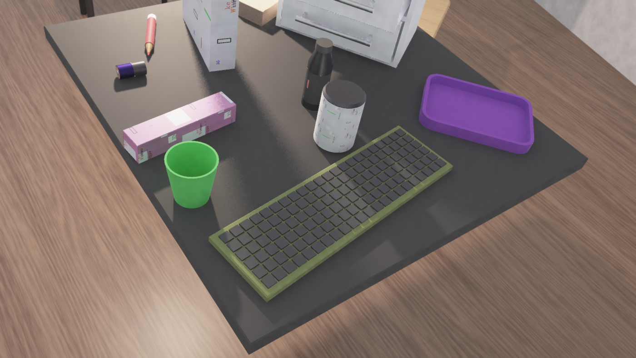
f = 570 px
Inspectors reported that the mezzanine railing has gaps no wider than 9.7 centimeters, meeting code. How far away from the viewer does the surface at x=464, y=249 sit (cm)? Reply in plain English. Roughly 206.2 centimeters.
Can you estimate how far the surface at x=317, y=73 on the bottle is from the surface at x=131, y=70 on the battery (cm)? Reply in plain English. 34.1 centimeters or so.
